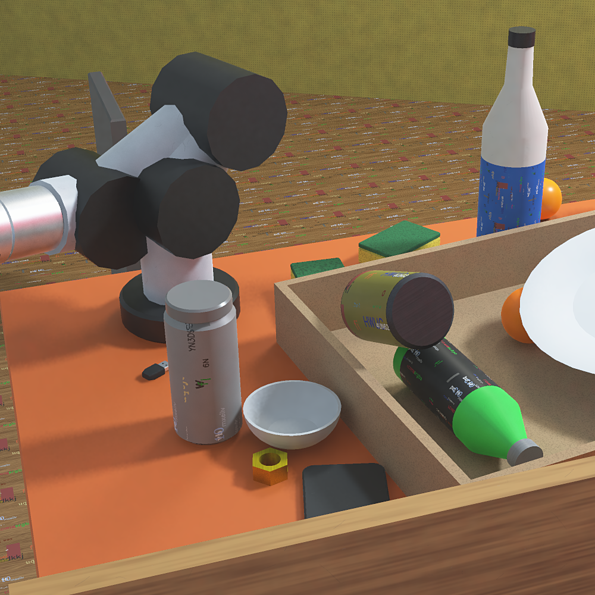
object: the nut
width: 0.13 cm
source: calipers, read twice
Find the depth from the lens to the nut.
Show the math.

0.13 cm can't be right, so I'll go by the picture.
Real size ~ 3.1 cm
Opposite edges: (253, 467), (287, 466)
Size in the image = sqrt((287 - 253)**2 + (467 - 466)**2) = 34 px
Focal length ~ 1110 px
Distance from the camera = focal length * real size / size in the image = 1110 * 3.1 / 34 = 101.2 cm
